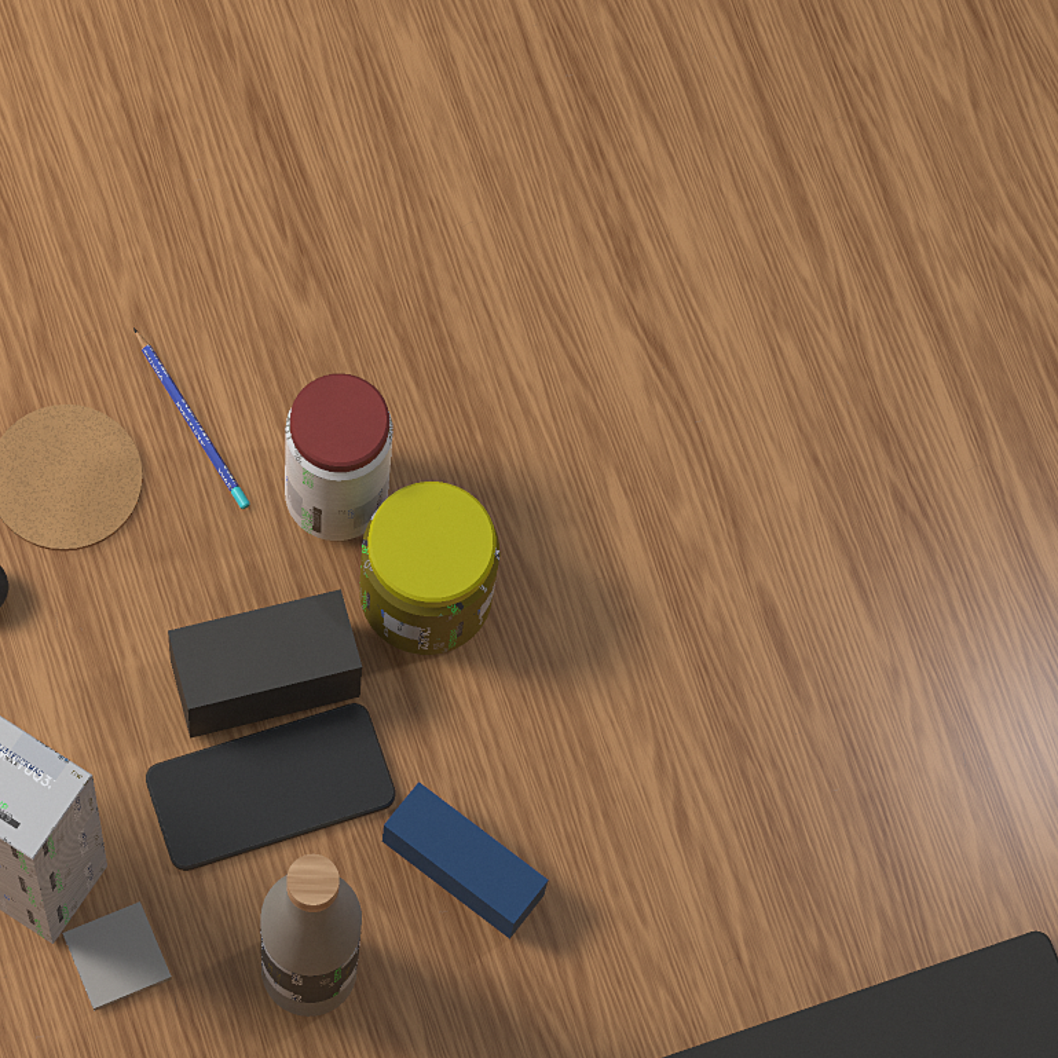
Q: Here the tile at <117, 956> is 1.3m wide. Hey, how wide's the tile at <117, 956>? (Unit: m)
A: Roughly 0.05m. The 1.3m figure must have the wrong number or unit.
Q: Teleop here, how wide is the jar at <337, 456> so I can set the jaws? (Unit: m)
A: 0.07m
